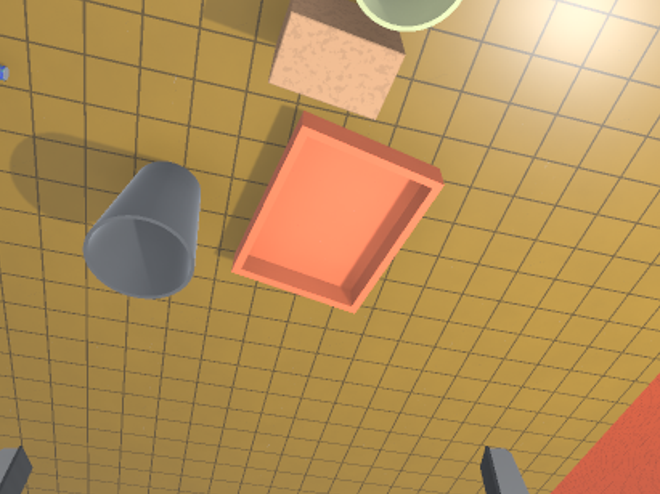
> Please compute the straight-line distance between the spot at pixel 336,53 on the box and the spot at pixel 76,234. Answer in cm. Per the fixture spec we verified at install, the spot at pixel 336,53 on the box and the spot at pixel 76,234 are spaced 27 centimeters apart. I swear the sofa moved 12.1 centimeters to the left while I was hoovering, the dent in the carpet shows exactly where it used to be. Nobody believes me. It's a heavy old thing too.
27 centimeters.
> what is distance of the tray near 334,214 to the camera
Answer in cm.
44.1 centimeters.
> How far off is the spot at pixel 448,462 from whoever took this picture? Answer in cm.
65.9 centimeters.
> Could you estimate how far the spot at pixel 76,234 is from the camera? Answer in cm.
45.8 centimeters.
